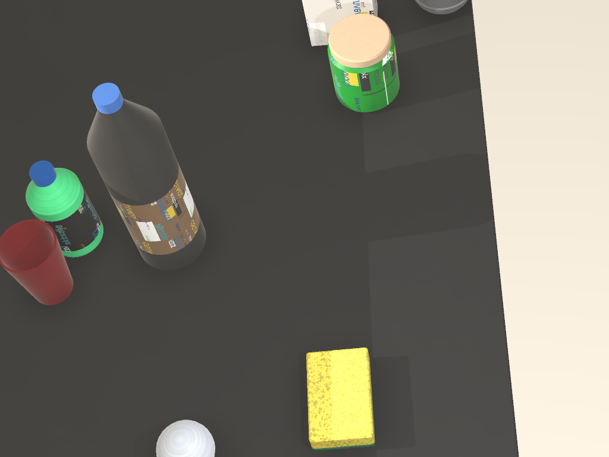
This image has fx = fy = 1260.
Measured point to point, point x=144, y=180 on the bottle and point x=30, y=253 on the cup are 0.24 m apart.
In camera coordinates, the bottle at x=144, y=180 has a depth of 1.42 m.
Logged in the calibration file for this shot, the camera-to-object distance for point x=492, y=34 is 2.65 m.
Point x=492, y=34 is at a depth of 2.65 m.
